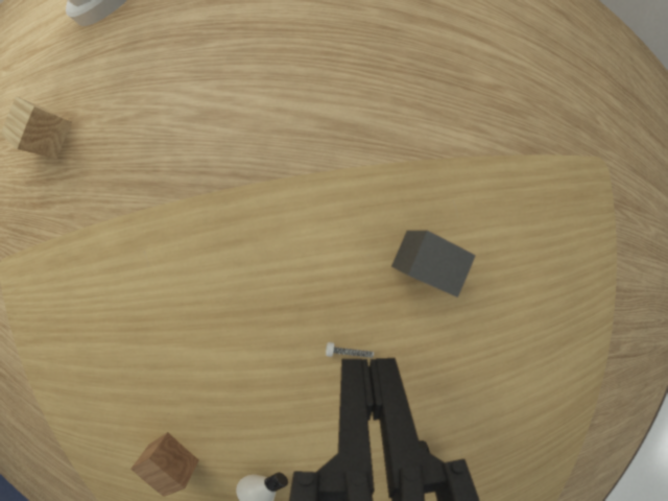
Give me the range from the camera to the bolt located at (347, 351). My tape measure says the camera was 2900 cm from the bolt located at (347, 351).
I think there's been a mix-up: it looks like 14.7 cm, not 2900 cm.
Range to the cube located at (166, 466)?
about 12.7 cm
